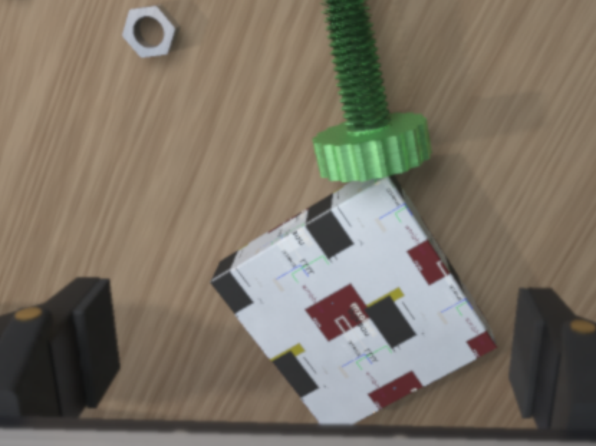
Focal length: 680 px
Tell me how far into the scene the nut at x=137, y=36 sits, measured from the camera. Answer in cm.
29.3cm
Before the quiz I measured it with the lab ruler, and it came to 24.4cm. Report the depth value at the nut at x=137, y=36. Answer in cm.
24.4cm
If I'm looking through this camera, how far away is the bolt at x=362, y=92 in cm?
22.3cm
